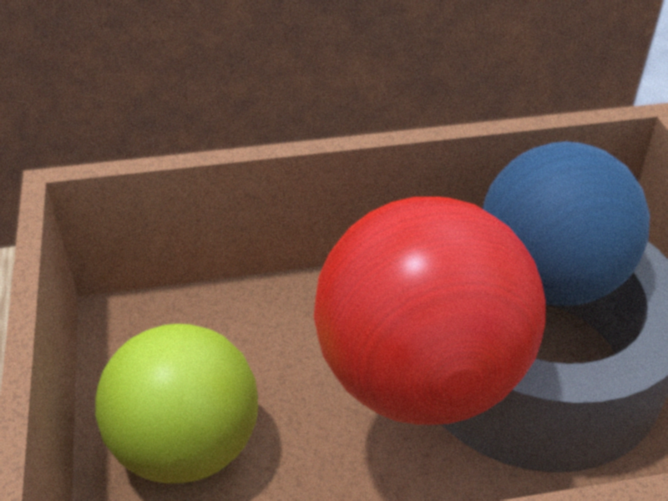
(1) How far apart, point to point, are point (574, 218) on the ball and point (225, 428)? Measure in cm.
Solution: around 15 cm
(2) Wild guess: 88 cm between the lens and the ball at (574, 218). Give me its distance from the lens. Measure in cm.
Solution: around 33 cm
